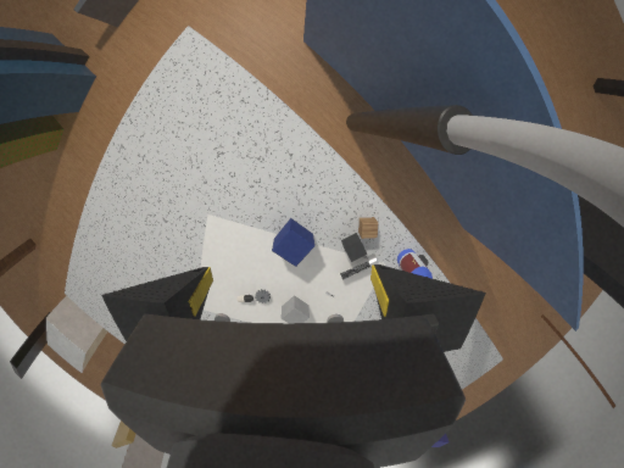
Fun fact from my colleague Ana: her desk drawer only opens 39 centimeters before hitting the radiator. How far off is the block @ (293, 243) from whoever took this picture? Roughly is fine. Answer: 40 centimeters
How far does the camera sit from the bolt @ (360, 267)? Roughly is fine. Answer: 47 centimeters
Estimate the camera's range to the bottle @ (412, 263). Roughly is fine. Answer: 43 centimeters
